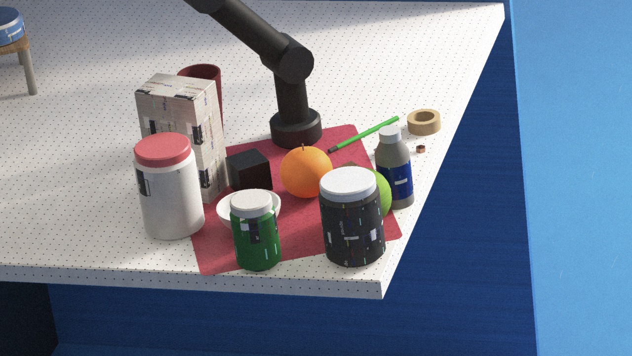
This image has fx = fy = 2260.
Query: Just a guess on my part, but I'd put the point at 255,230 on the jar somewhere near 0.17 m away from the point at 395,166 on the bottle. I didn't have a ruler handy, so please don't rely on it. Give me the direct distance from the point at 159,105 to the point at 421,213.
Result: ~0.87 m.
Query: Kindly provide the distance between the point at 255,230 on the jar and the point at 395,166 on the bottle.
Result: ~0.23 m.
